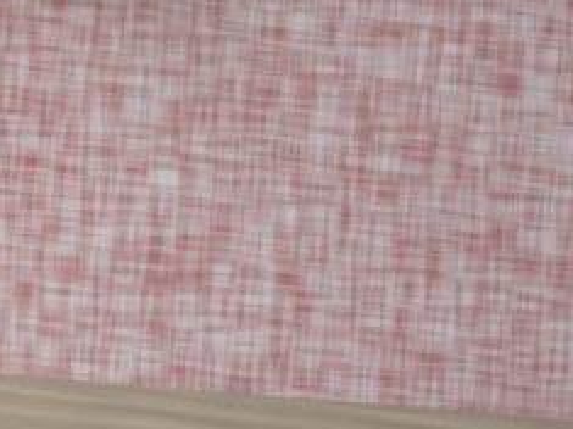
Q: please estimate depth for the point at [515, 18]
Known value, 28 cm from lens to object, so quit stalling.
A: Relative to the camera, the point at [515, 18] sits at a depth of 28 cm.
